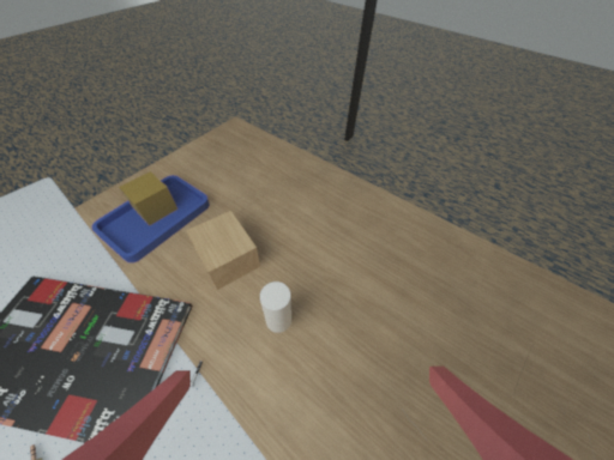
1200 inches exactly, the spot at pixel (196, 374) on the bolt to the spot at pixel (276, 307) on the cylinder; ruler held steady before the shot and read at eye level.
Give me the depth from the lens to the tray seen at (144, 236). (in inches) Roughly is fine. 15 inches.
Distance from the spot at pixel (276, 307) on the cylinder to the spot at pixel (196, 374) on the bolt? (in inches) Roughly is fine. 1200 inches can't be right. It looks like about 4 inches.
